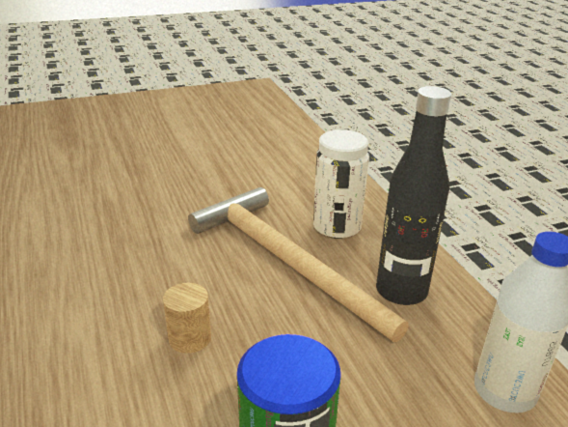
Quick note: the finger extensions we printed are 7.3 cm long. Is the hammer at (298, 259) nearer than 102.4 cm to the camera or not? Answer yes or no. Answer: yes
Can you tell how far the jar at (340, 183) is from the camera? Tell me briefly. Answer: Depth: 68.6 cm.
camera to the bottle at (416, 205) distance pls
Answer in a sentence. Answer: That's 56.2 cm.
